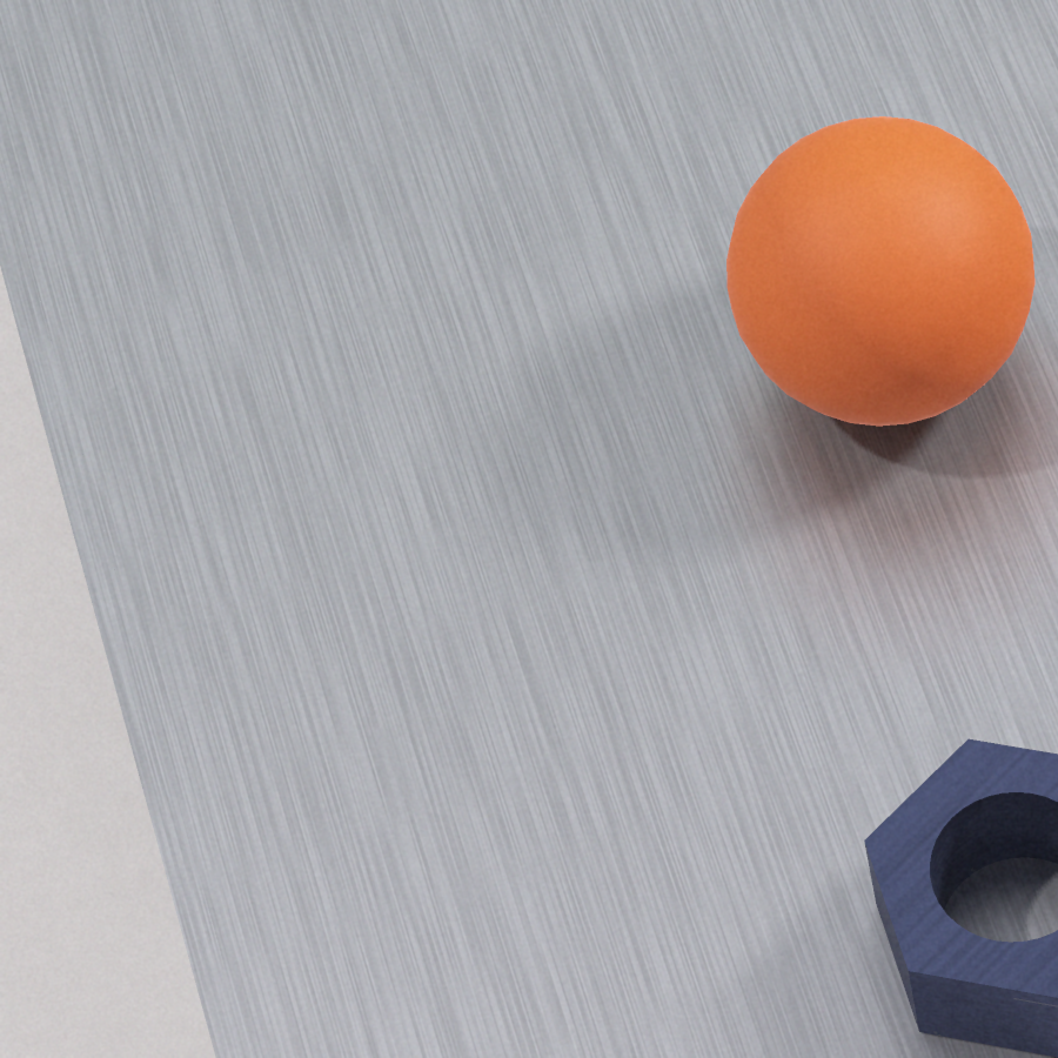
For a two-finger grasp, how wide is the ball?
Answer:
3.9 centimeters
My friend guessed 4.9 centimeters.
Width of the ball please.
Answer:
3.9 centimeters
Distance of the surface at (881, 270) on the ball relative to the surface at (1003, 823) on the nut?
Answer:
7.1 centimeters
